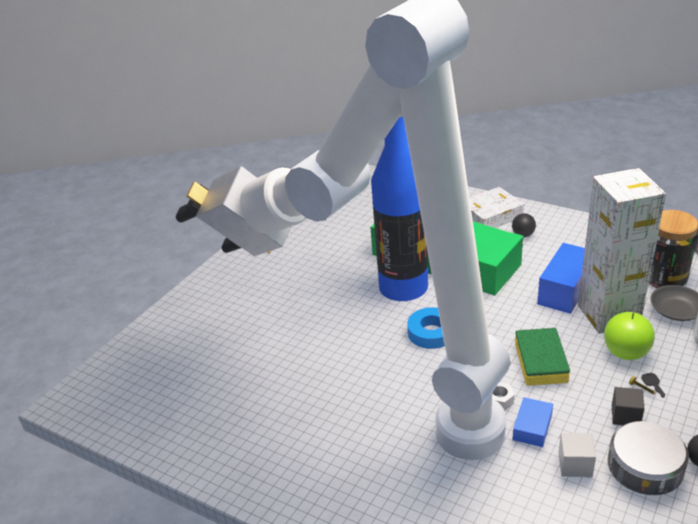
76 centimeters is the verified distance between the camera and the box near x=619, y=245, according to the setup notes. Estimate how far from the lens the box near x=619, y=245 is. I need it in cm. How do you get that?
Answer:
Distance from the camera ~ 76.0 cm (from the question)
No estimate is needed, so the answer is 76.0 cm.
